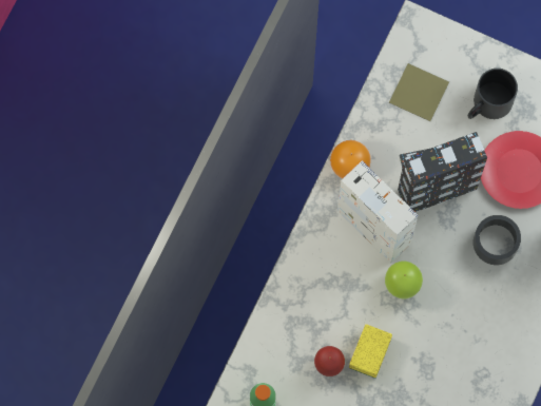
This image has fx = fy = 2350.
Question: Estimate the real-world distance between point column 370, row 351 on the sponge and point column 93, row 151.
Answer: ~4.3 ft

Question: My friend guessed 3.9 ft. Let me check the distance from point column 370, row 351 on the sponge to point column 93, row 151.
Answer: ~4.3 ft

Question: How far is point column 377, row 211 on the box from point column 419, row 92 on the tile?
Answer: ~1.3 ft

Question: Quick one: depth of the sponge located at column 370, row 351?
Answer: ~15.6 ft

